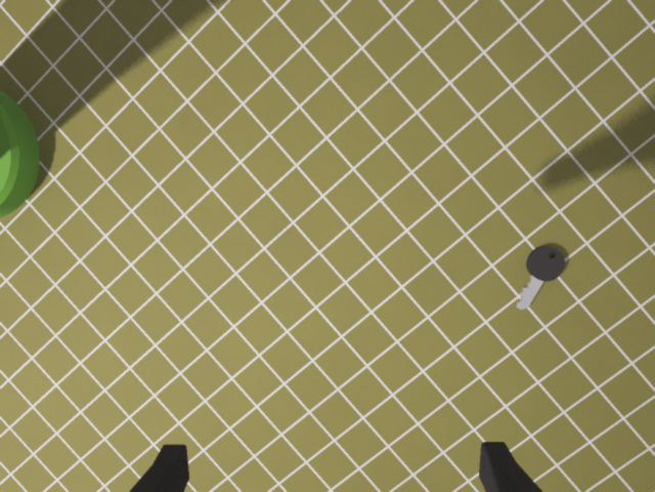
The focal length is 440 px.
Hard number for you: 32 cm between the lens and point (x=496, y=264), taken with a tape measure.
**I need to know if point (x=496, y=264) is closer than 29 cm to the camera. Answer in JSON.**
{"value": false}

